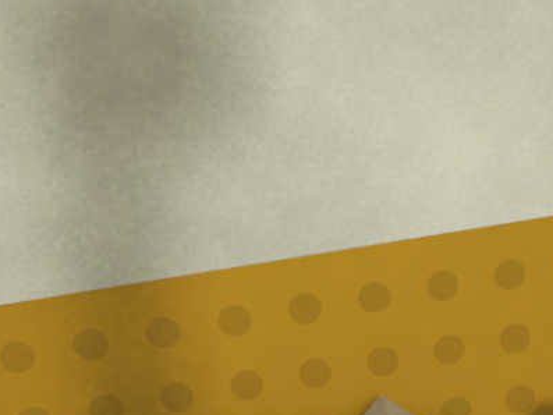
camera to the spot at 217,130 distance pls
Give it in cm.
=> It's about 14 cm away.
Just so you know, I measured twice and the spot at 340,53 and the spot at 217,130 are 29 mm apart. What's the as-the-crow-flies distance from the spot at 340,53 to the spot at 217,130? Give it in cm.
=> 2.9 cm
